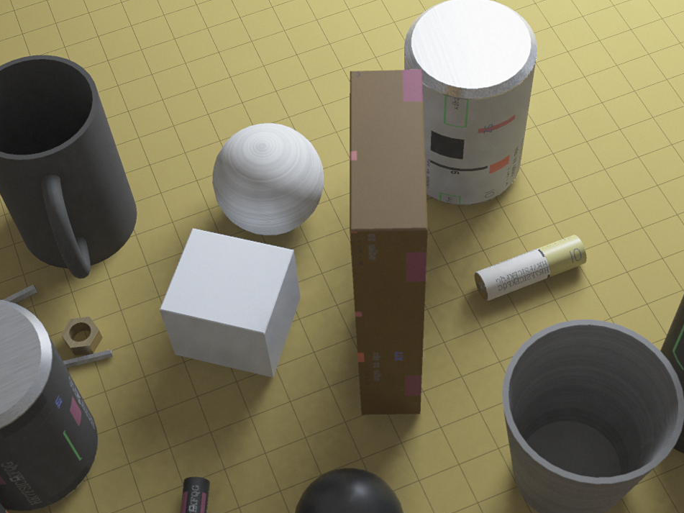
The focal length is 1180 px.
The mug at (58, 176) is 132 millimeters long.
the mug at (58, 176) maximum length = 132 millimeters
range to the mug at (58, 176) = 652 millimeters
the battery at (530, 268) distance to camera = 699 millimeters
